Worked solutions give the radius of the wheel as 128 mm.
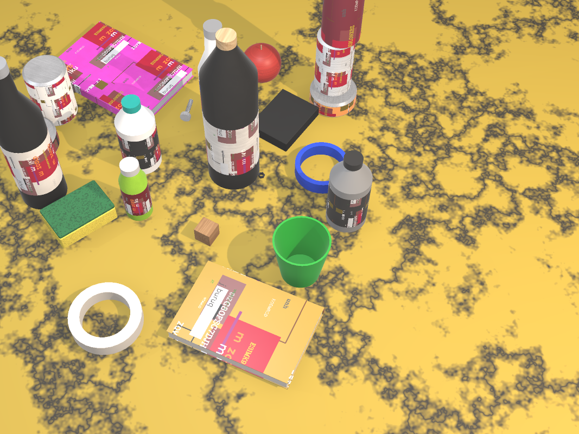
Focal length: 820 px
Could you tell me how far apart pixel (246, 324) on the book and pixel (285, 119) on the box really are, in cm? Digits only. 40.6
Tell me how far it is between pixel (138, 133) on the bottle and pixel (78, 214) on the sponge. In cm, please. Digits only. 16.1
